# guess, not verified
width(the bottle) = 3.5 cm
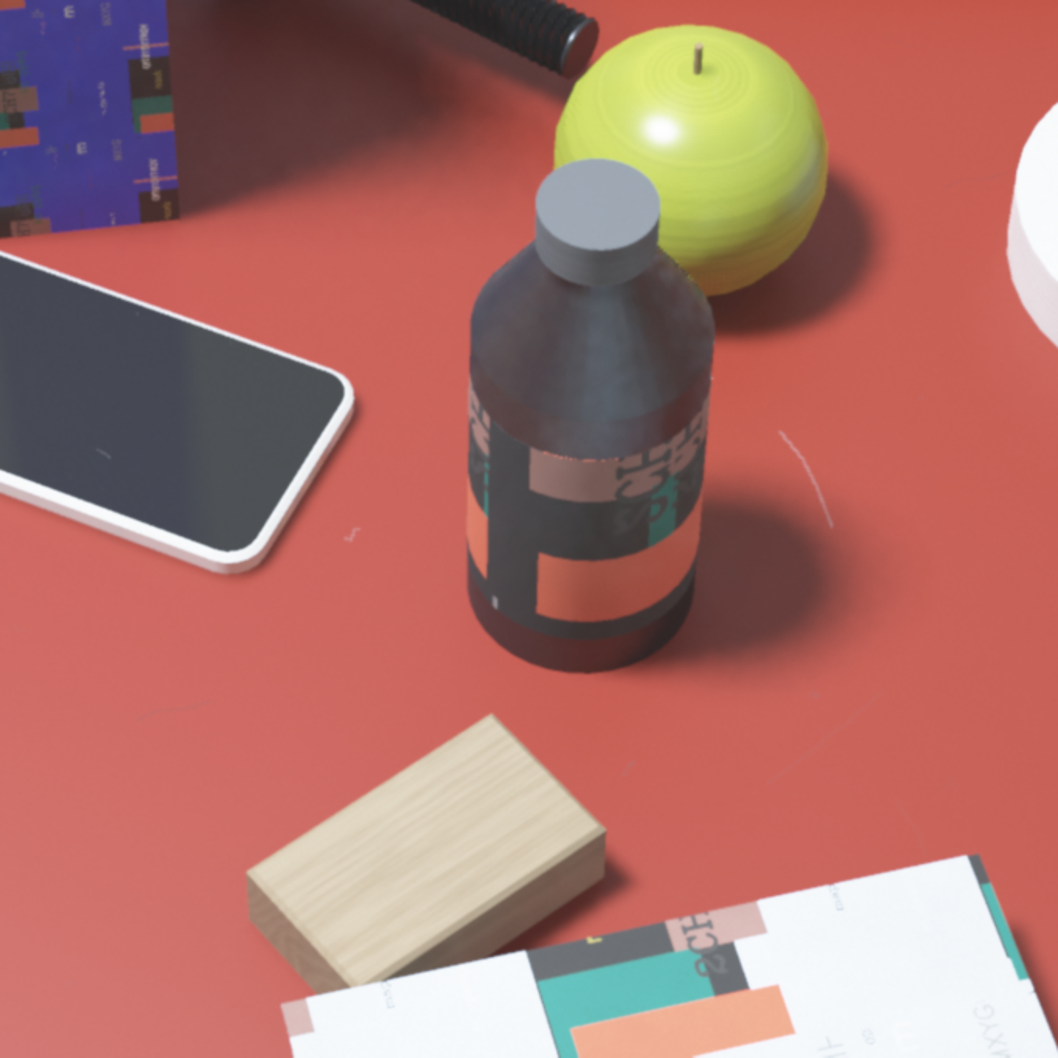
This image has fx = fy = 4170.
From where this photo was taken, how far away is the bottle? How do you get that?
Physical size ≈ 5.9 cm
Edges: (470, 414), (707, 418)
Size in pixels = sqrt((707 - 470)^2 + (418 - 414)^2) = 237 px
Depth = focal length * physical size / size in pixels = 4170 * 5.9 / 237 = 103.8 cm
